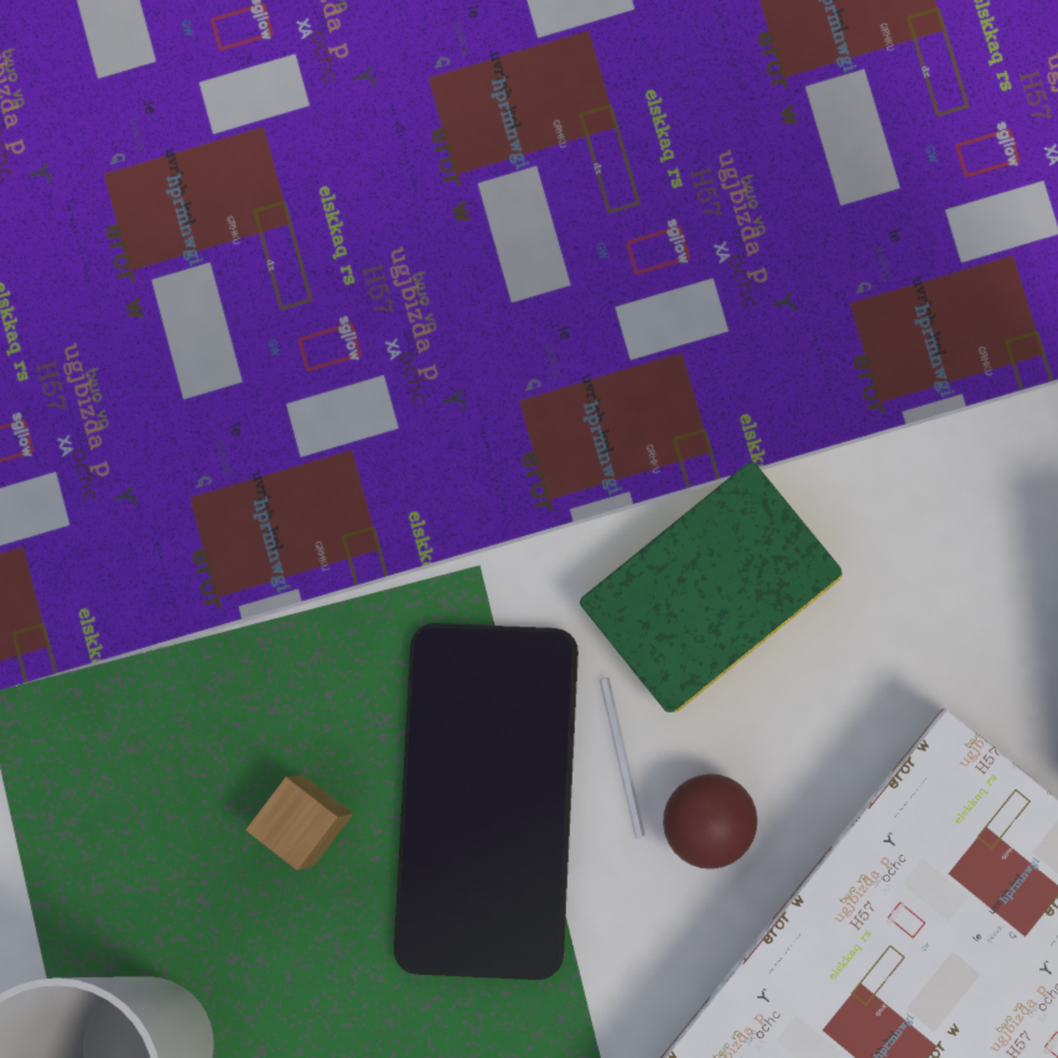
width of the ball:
1.6 in
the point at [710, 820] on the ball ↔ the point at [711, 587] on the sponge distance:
4.1 in
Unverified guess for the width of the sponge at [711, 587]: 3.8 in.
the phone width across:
3.1 in
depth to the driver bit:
38.7 in
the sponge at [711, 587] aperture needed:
2.7 in
